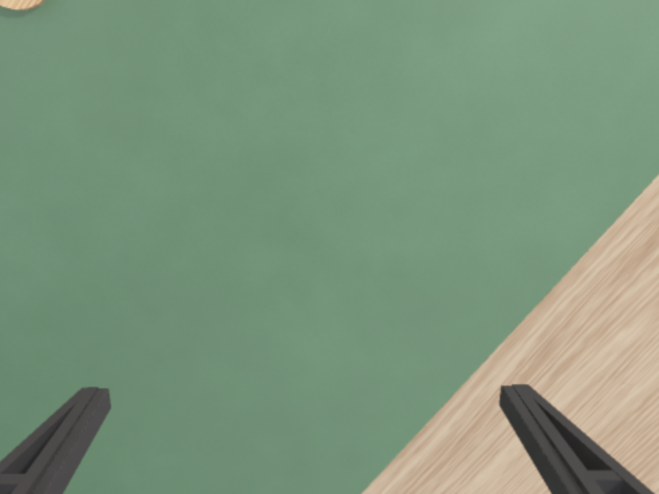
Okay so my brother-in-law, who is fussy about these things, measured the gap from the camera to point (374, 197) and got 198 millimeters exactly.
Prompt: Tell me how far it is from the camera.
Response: 198 millimeters

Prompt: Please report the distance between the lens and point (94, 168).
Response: About 187 millimeters

